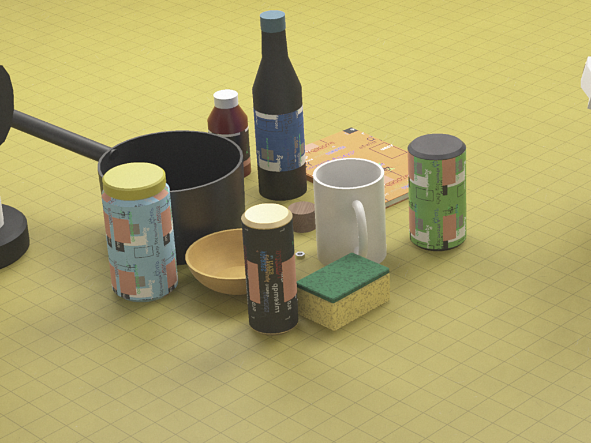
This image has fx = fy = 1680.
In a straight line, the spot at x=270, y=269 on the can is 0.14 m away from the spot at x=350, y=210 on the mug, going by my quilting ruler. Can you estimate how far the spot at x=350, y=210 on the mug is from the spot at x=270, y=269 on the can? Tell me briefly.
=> It's 0.14 m, as stated.
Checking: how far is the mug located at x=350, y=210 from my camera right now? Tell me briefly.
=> That's 1.6 m.
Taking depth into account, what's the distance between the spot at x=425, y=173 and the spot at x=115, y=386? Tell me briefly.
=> It comes to 0.37 m.
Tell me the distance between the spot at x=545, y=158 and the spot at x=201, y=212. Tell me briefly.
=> I get 0.42 m.
